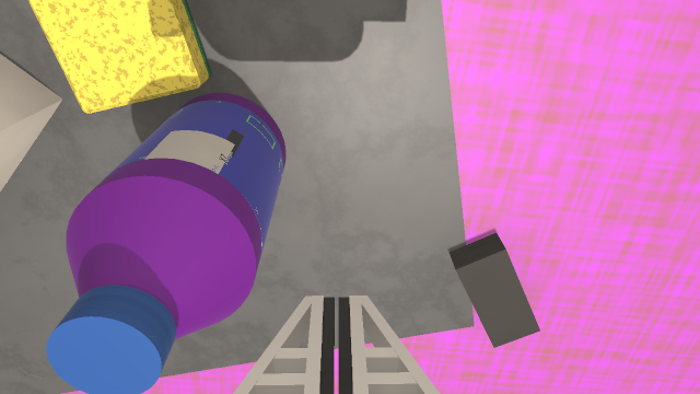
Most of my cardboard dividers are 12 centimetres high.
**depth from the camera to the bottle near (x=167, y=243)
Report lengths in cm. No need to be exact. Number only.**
14

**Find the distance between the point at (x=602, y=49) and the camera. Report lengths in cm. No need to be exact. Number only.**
24

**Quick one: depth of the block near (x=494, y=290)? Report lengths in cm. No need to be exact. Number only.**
29

